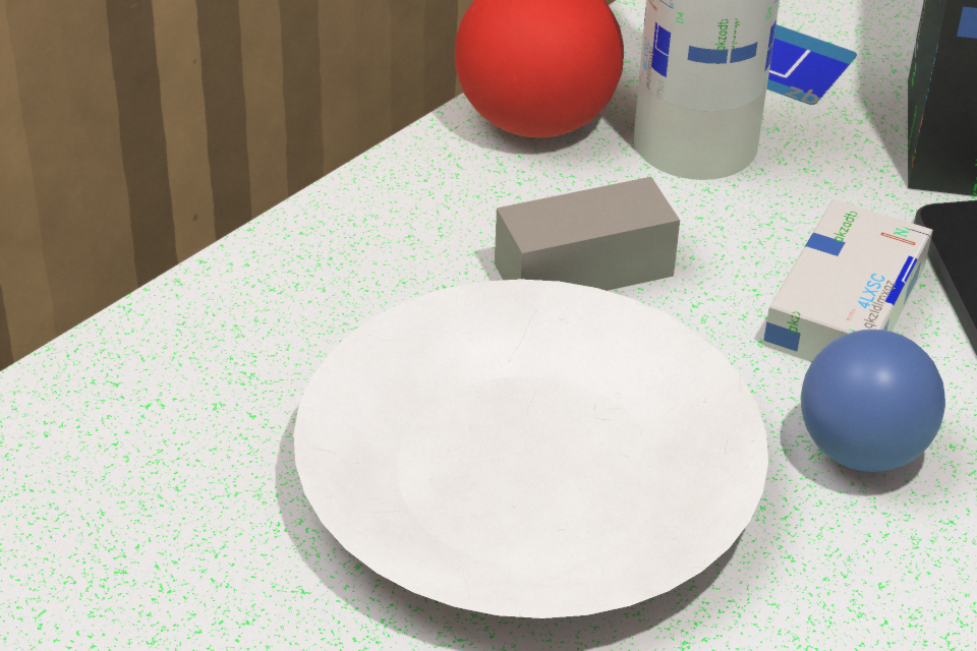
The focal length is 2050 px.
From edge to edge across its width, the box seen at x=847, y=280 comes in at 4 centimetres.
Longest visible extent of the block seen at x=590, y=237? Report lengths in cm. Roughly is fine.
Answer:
7 centimetres
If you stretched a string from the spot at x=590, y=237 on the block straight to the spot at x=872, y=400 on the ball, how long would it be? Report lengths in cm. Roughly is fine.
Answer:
12 centimetres
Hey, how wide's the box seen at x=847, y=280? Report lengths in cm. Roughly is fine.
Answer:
4 centimetres
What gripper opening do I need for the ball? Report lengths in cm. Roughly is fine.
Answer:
4 centimetres
